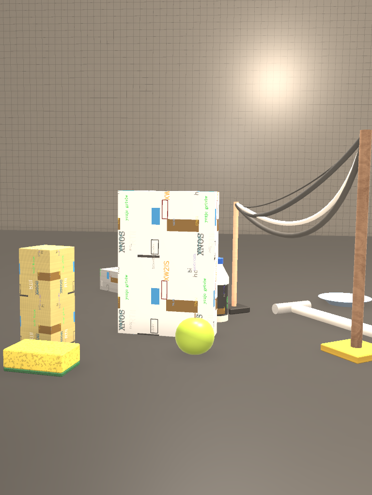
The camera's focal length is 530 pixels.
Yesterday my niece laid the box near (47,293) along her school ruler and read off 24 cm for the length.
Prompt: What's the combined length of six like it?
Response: That comes to 144 cm.

